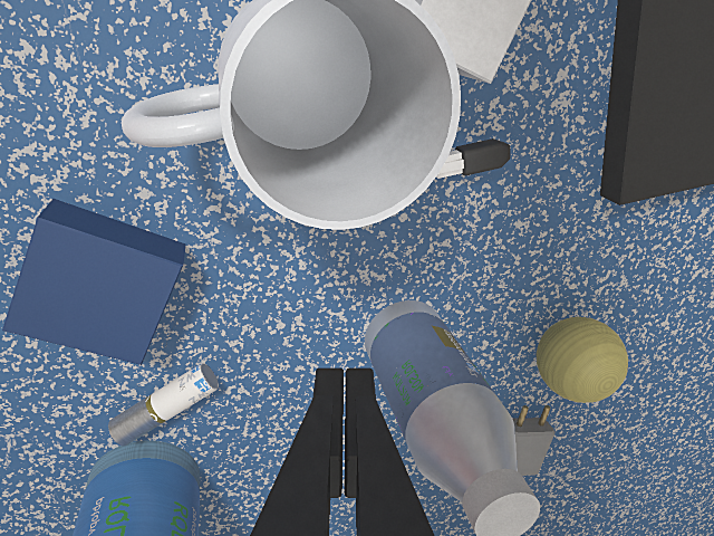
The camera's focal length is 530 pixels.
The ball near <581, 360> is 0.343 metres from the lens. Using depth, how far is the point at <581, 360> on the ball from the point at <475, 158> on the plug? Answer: 0.15 metres
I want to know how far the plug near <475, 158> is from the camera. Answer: 0.302 metres
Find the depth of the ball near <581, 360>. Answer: 0.343 metres
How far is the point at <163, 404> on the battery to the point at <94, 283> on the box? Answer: 0.094 metres
